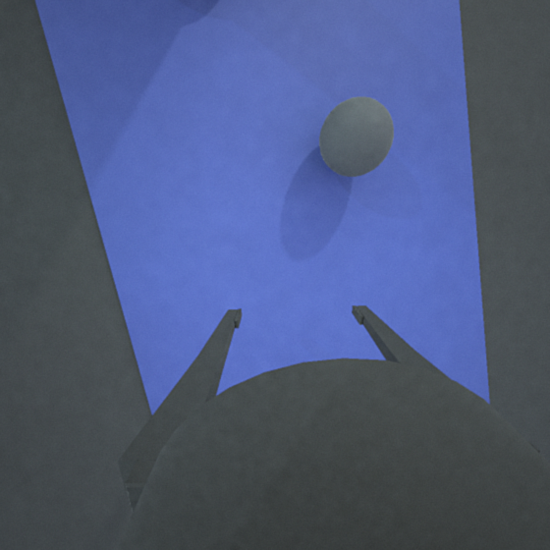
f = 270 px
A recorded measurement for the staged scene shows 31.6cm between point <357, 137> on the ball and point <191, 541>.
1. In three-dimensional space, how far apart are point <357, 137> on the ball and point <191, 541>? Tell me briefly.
Based on your figure, 31.6cm.
